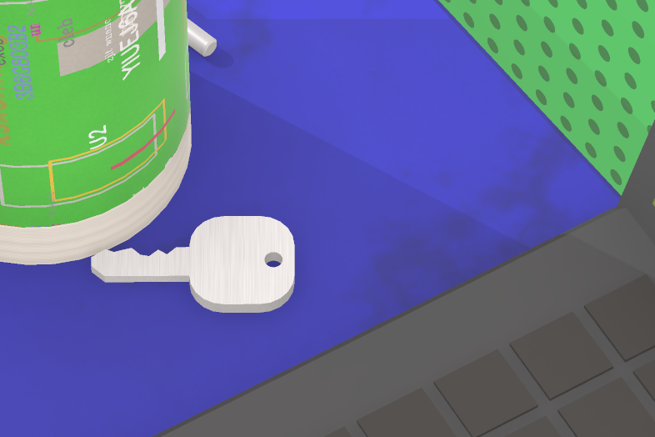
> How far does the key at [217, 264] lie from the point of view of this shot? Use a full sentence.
The key at [217, 264] has a depth from the camera of 72 cm.
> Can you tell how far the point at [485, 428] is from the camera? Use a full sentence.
Measured from the camera, the point at [485, 428] is 68.5 cm away.
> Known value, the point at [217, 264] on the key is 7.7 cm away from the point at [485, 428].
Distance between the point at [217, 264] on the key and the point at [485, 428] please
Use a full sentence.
A straight line from the point at [217, 264] on the key to the point at [485, 428] would be 7.7 cm long.
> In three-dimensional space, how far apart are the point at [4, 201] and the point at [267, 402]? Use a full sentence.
As the crow flies, the point at [4, 201] to the point at [267, 402] is 7.4 cm.
